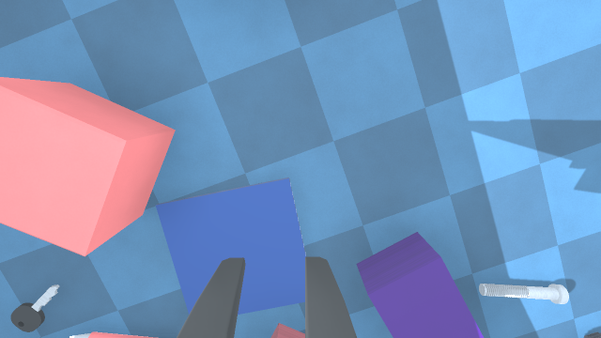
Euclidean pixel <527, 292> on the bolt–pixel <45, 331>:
33 cm
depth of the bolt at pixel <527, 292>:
21.4 cm
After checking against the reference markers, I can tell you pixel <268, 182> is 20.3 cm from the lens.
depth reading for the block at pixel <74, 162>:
14.1 cm
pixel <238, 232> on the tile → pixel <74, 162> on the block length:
10 cm
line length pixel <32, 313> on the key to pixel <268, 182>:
18.5 cm
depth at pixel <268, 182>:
20.3 cm
